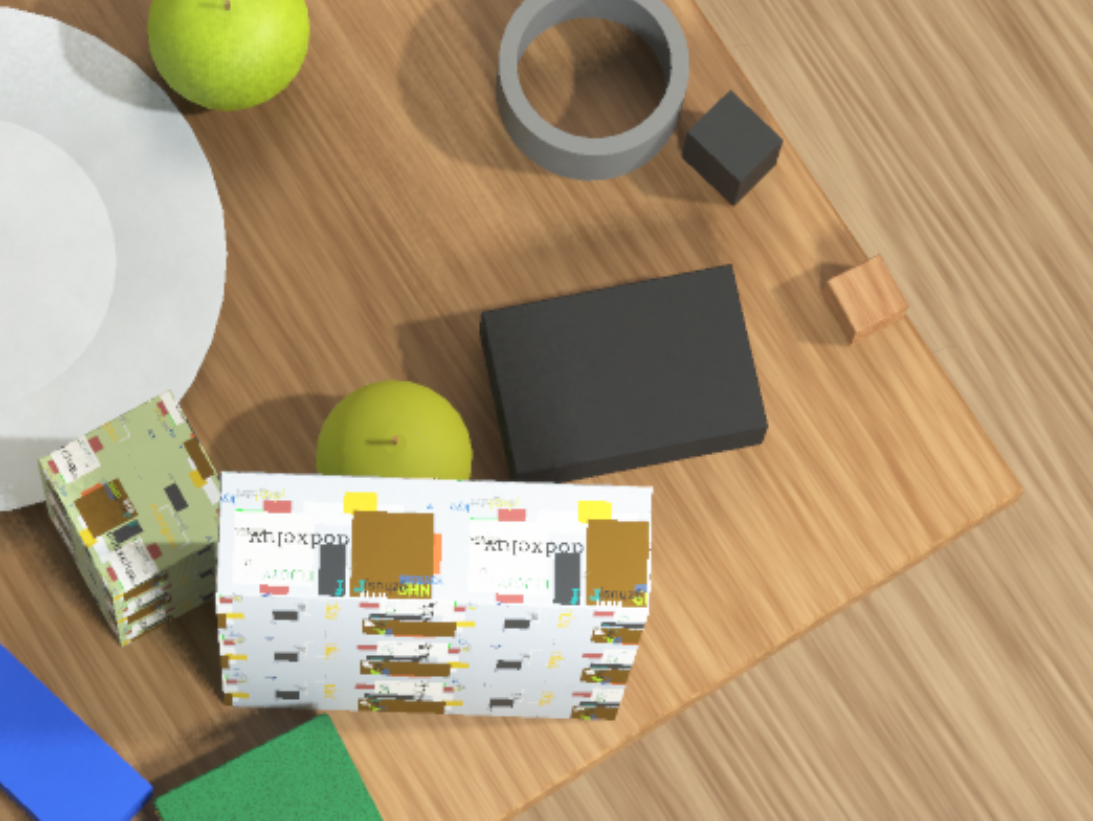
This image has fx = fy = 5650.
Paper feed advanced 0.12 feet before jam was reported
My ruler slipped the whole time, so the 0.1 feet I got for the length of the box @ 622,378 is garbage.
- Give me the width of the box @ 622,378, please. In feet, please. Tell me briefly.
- Edge to edge, the box @ 622,378 spans 0.3 feet.
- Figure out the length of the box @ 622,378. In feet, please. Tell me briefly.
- The true length of the box @ 622,378, not its pixel size, is 0.4 feet.
